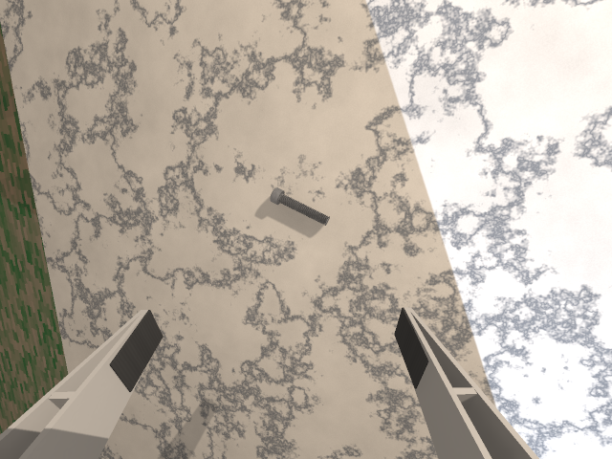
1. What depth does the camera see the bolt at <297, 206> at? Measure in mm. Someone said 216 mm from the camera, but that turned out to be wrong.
~180 mm
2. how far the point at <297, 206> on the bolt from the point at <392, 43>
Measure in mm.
~127 mm
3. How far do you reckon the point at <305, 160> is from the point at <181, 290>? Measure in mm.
~174 mm
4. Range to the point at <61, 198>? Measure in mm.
~252 mm
